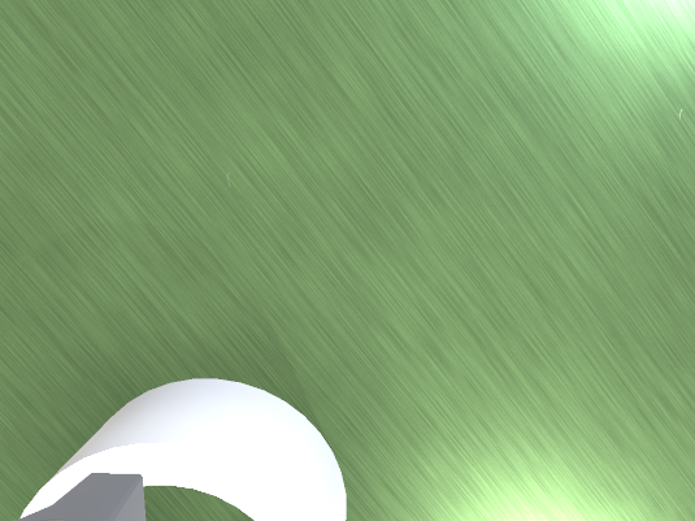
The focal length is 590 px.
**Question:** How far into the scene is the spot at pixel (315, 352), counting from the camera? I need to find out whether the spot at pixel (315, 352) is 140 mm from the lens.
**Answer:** 217 mm

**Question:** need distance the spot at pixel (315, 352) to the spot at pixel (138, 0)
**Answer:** 134 mm

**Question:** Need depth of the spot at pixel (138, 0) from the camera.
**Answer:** 197 mm

